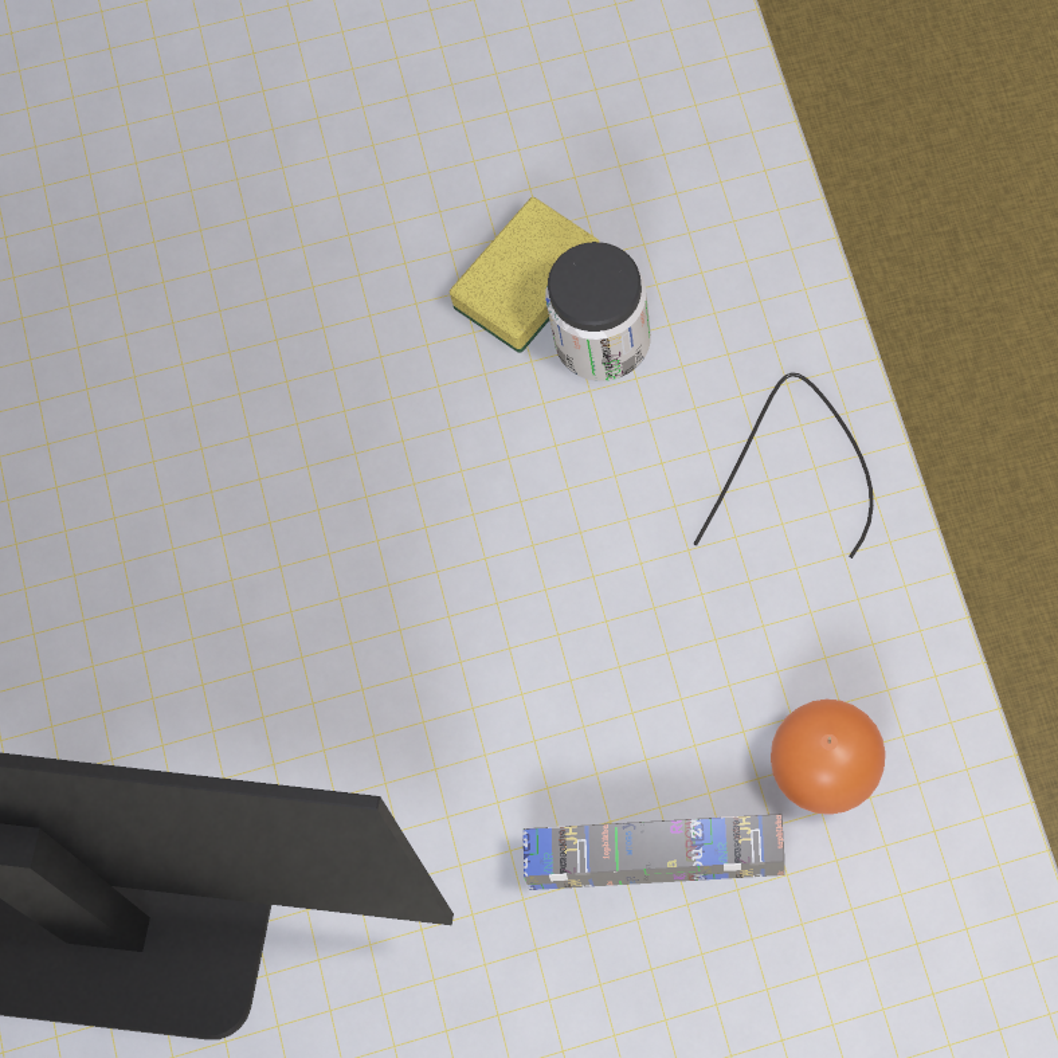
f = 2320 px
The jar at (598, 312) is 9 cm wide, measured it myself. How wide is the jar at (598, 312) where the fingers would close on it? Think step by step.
Real size ≈ 9.0 cm (from the question)
There's nothing to calculate: the width is 9.0 cm.
